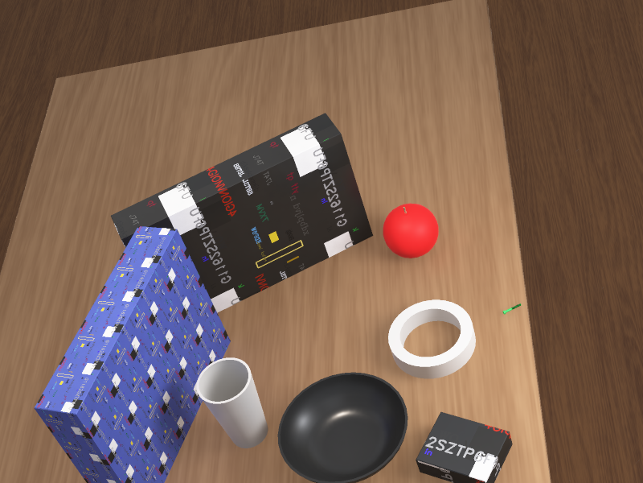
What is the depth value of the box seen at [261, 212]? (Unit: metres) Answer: 1.52
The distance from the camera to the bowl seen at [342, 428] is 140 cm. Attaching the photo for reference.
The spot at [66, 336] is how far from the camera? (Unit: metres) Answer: 1.63
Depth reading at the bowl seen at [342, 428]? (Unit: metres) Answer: 1.4
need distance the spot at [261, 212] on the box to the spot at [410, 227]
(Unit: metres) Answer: 0.19
